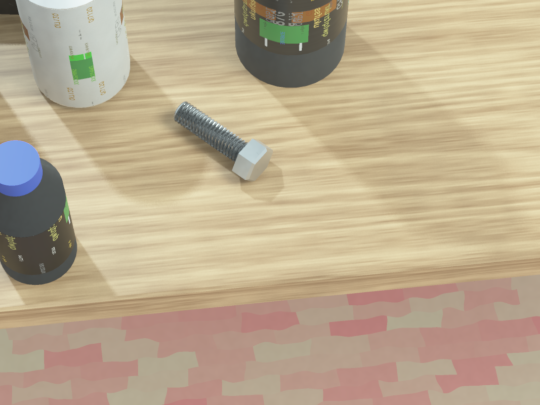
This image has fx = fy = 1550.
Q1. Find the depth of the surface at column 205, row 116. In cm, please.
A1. The camera is separated from the surface at column 205, row 116 by 102.1 cm.

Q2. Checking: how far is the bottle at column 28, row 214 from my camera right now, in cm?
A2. The camera sees the bottle at column 28, row 214 at a depth of 91 cm.

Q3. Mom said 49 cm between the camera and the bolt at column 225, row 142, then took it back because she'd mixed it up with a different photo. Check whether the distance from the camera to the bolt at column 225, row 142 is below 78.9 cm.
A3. no

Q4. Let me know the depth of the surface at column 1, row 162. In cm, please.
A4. The depth of the surface at column 1, row 162 is 89.6 cm.

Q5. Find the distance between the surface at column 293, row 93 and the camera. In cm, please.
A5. The surface at column 293, row 93 is at a depth of 105.2 cm.

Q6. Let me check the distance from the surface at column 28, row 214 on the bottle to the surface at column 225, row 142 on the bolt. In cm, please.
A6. Taking depth into account, the surface at column 28, row 214 on the bottle and the surface at column 225, row 142 on the bolt are 15.9 cm apart.

